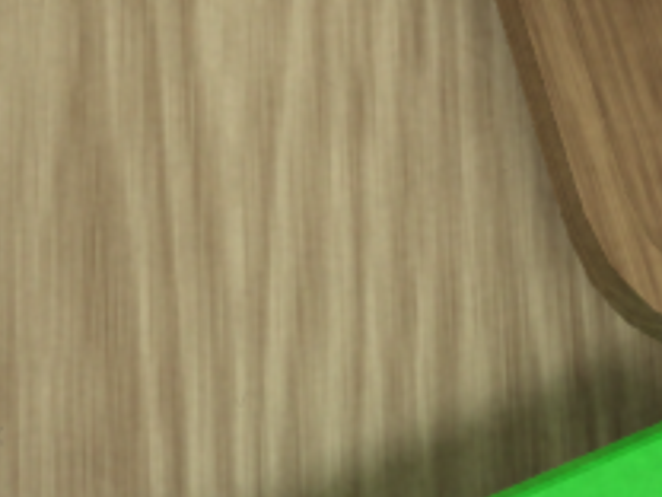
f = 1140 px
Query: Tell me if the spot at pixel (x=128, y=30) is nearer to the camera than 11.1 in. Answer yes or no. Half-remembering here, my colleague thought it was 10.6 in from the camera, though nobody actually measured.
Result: yes
